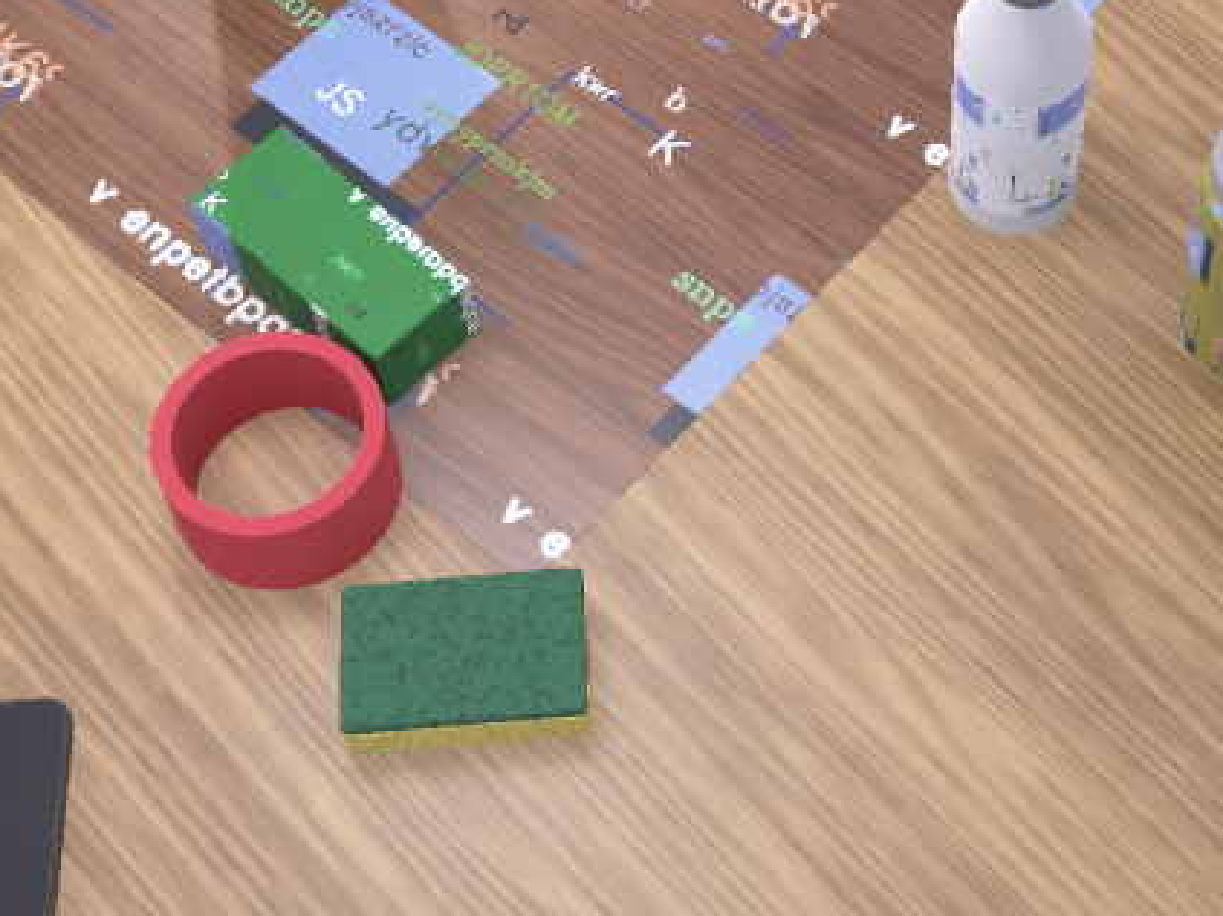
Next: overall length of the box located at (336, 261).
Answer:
12.3 cm.
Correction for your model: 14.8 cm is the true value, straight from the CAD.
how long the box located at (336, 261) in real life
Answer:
14.8 cm.
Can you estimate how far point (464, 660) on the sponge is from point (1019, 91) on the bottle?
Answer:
37.8 cm.
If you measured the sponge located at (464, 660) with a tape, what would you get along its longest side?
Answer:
11.3 cm.
